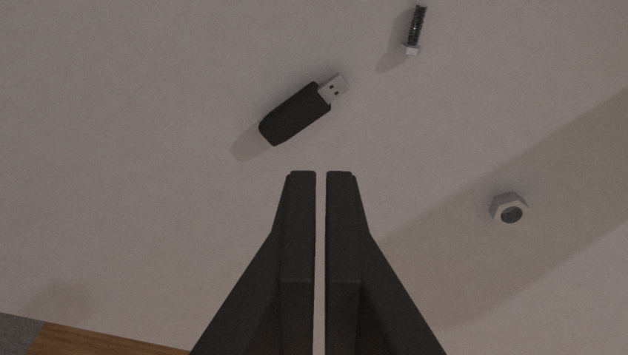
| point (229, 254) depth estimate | 26.5 cm |
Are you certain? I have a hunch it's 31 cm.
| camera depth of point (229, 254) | 26.5 cm |
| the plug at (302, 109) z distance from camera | 20.3 cm |
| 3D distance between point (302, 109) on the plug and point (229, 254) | 10.6 cm |
